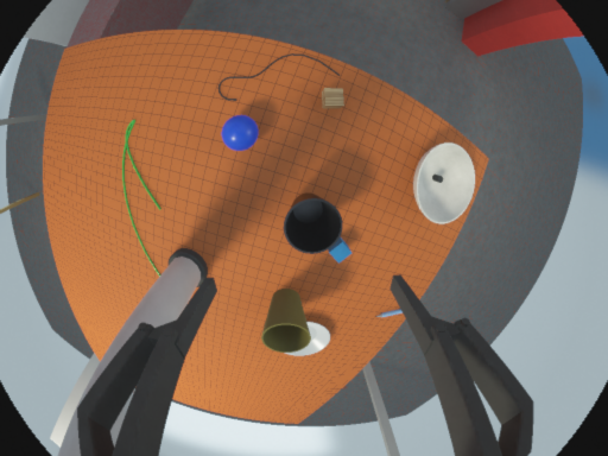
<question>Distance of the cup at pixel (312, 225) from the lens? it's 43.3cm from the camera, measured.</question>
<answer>The cup at pixel (312, 225) sits 43.3cm from the camera.</answer>
